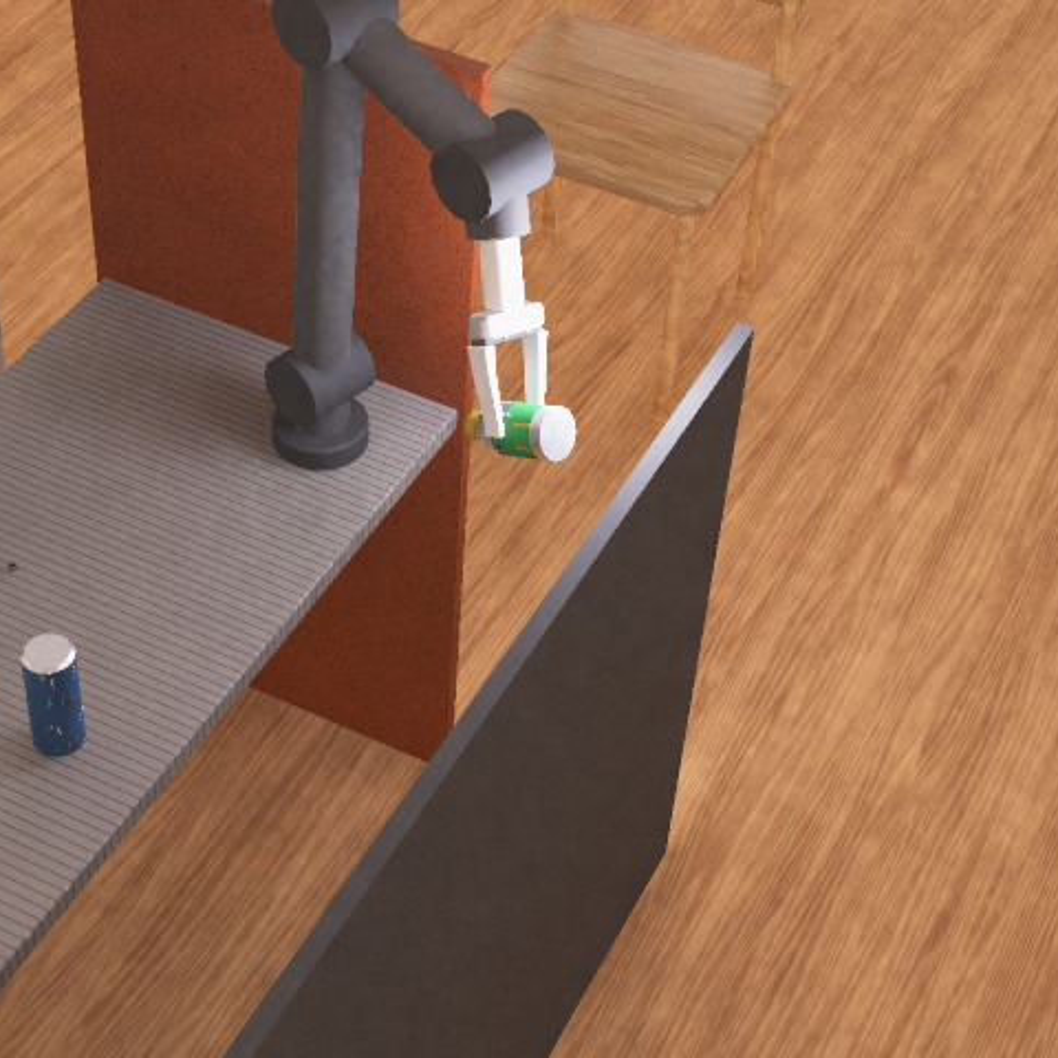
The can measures 0.05 m across.
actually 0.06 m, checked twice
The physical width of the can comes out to 0.06 m.
